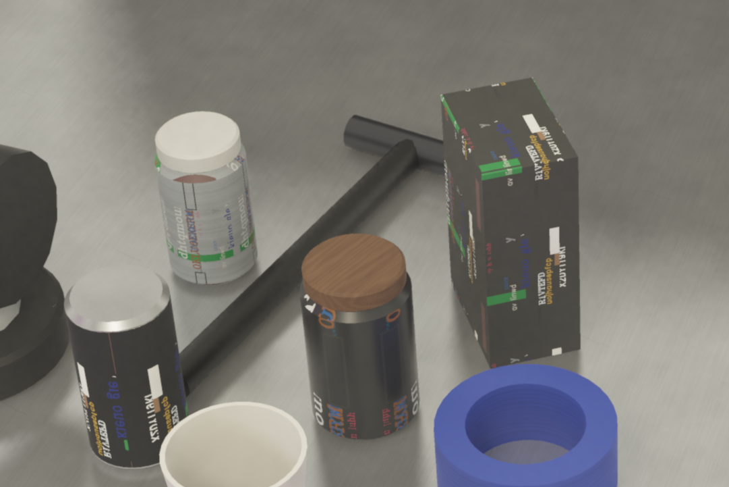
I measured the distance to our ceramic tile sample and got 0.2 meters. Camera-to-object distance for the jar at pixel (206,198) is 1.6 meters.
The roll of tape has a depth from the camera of 1.5 meters.
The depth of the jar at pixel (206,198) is 1.6 meters.
